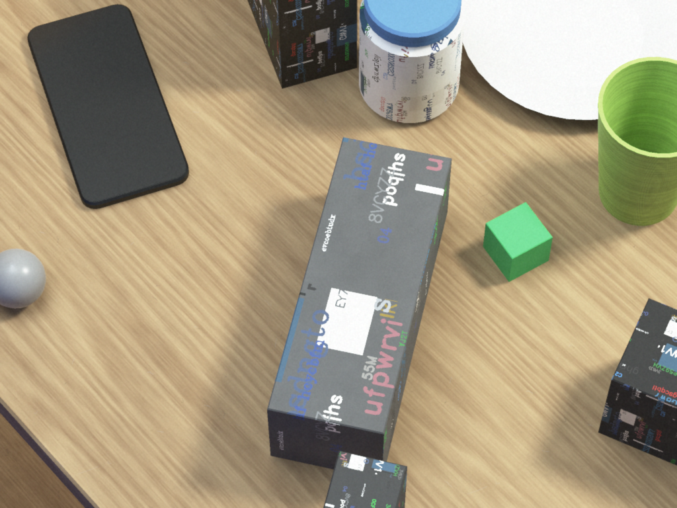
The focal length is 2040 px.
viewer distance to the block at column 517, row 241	1.35m
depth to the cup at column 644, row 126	1.39m
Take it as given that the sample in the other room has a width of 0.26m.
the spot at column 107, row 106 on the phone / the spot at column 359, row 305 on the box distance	0.27m
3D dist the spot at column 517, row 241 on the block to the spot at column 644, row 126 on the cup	0.13m
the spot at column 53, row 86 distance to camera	1.45m
